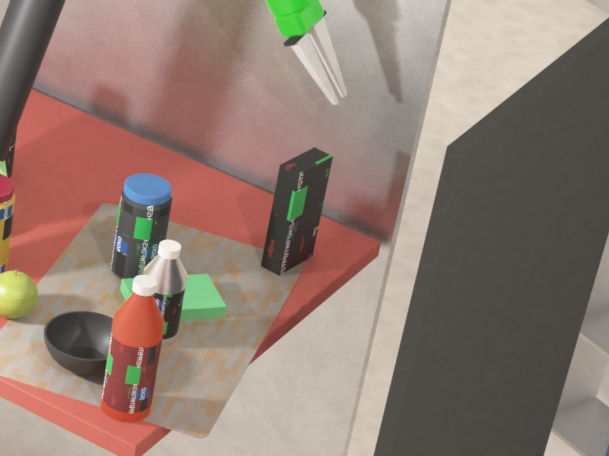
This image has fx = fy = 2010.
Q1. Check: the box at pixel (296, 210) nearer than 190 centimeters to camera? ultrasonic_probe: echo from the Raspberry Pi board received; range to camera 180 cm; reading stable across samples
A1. Nope

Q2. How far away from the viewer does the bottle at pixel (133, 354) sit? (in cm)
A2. 260

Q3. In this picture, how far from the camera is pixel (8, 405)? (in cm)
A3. 375

